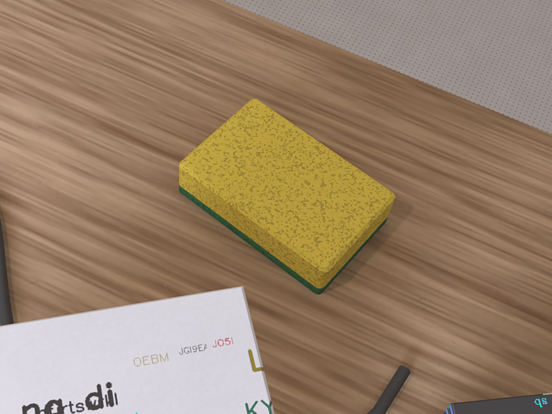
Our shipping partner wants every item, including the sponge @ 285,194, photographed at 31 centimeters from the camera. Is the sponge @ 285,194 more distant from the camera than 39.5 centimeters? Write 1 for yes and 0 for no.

1

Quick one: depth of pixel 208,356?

24.4 centimeters

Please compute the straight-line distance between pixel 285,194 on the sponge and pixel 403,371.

11.8 centimeters

